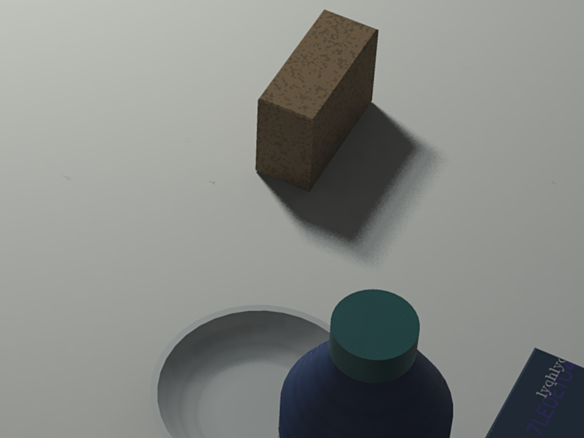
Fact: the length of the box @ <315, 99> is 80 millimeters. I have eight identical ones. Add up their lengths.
640 millimeters
